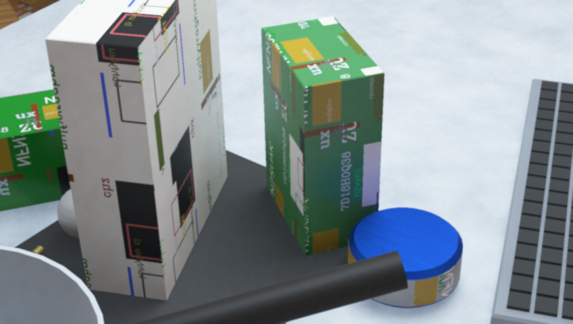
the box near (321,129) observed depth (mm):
702
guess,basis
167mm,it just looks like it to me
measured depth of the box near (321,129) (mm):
702
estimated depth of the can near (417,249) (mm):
712
